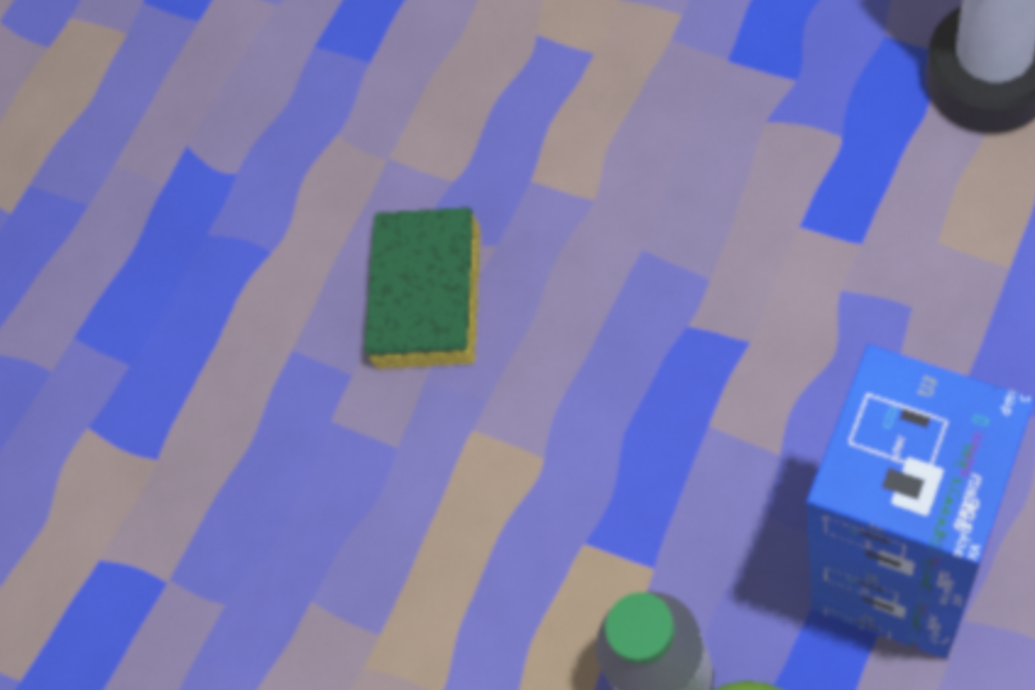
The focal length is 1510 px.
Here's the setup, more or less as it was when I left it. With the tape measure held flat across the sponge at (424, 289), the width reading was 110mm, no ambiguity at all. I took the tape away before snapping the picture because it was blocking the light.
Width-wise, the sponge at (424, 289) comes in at 110mm.
